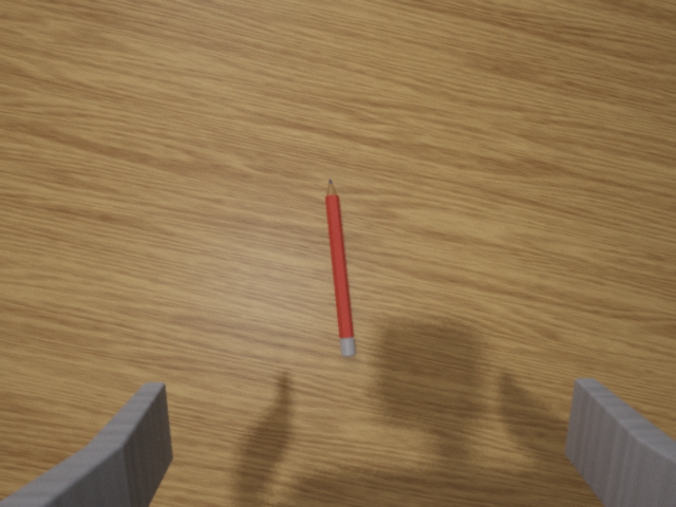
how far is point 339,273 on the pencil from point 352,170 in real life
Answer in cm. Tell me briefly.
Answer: Roughly 7.9 cm in a straight line.
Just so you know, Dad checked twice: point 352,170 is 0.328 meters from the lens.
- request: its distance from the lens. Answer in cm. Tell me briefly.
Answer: The depth is 32.8 cm.
